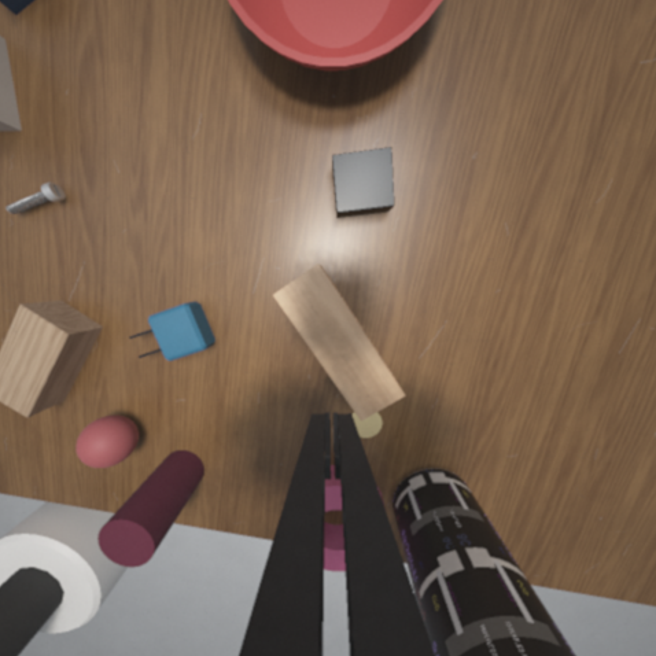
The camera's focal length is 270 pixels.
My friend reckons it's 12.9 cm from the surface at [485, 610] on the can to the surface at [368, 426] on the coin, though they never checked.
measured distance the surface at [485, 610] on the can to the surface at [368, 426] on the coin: 9.3 cm.
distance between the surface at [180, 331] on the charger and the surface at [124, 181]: 9.2 cm.
